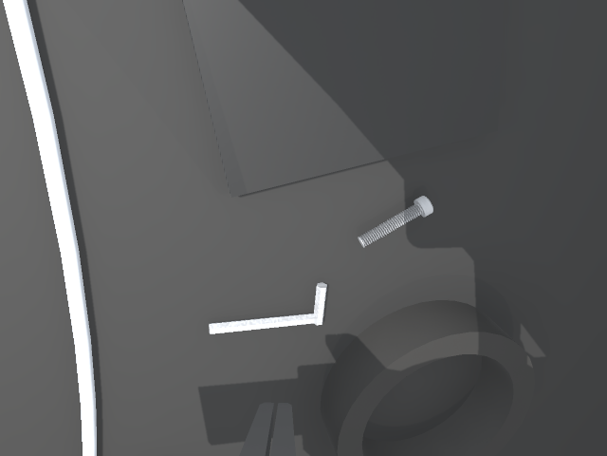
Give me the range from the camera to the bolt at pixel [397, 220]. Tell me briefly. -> Roughly 175 millimetres.
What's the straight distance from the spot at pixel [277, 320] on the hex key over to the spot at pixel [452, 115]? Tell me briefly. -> Roughly 103 millimetres.
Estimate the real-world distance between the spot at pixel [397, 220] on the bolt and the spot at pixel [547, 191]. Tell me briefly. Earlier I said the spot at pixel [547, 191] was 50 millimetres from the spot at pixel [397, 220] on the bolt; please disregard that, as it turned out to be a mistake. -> Roughly 74 millimetres.
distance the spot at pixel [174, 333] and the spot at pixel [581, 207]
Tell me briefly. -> About 187 millimetres.
